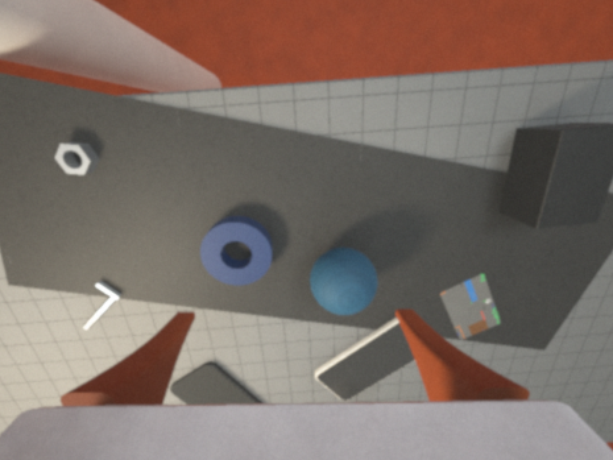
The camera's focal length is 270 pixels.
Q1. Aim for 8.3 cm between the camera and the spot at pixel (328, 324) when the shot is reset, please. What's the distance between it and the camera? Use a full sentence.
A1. Along the camera's viewing axis, the spot at pixel (328, 324) is 34 cm out.

